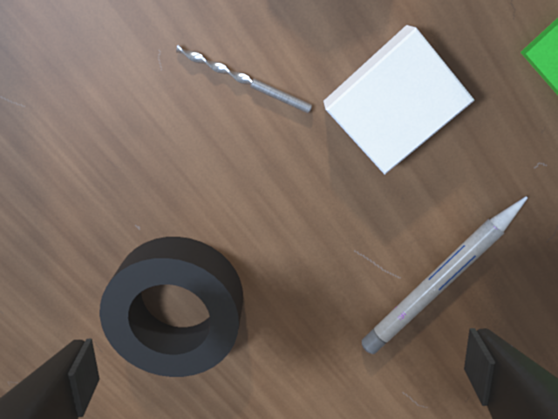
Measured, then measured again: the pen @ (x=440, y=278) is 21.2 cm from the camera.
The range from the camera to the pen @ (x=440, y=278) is 21.2 cm.
